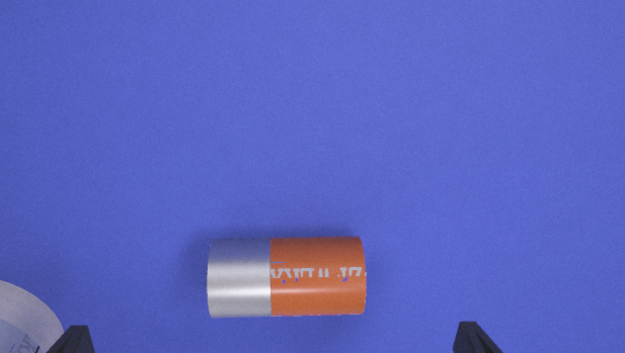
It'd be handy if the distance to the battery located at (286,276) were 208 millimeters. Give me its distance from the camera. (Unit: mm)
155 millimeters
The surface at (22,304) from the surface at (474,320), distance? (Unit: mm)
172 millimeters
